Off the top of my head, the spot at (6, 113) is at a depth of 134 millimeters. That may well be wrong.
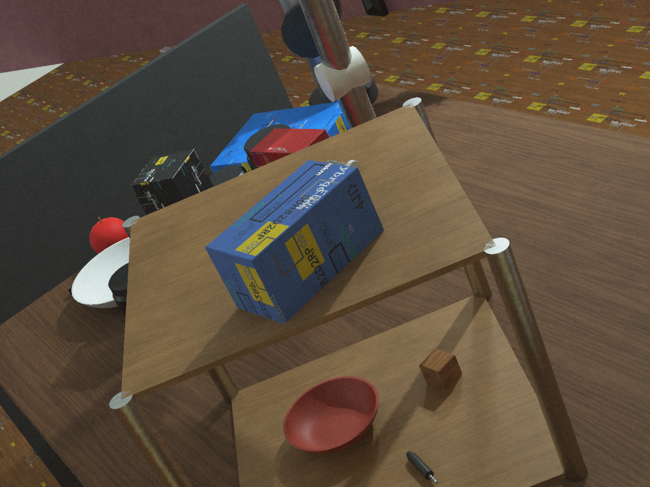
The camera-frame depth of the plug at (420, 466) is 1003 millimeters.
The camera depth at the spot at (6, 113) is 5576 millimeters.
